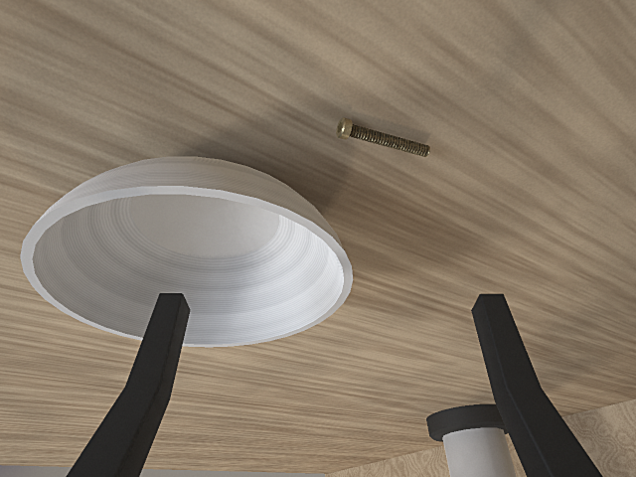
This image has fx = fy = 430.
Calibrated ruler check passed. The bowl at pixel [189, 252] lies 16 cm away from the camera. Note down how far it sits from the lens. 16 cm
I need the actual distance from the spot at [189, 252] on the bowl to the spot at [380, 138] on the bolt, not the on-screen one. about 8.4 cm
